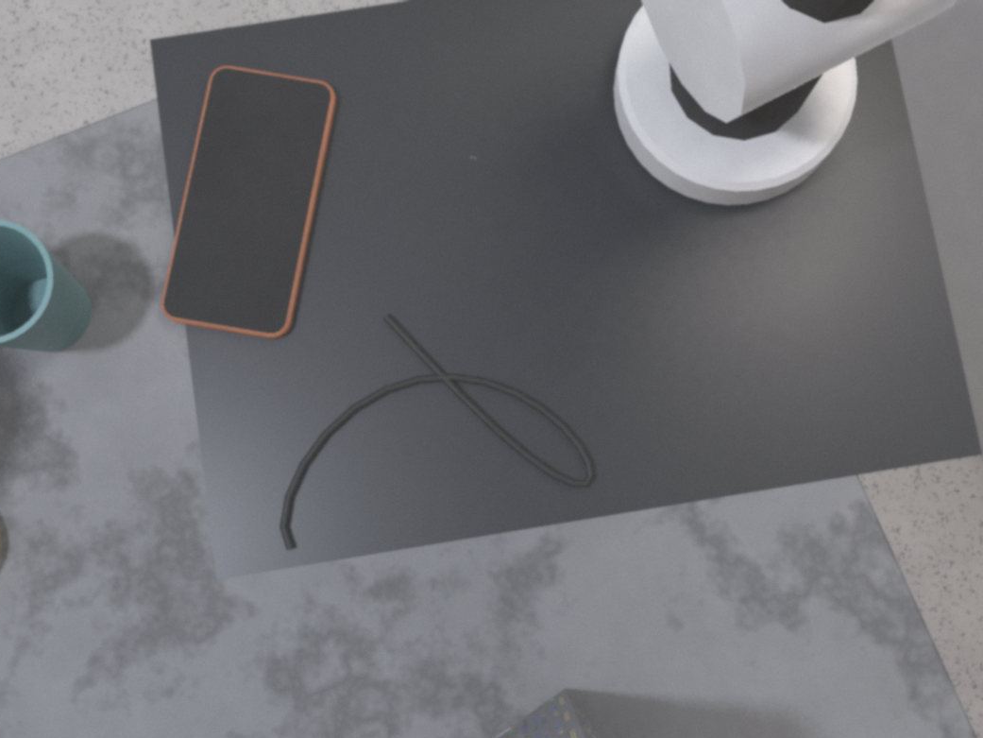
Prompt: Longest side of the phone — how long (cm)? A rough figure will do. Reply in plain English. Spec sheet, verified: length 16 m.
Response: It looks closer to 16 centimeters, so I'd double-check that 16 m.

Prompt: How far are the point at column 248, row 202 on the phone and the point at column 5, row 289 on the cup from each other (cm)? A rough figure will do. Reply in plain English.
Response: Roughly 15 centimeters.

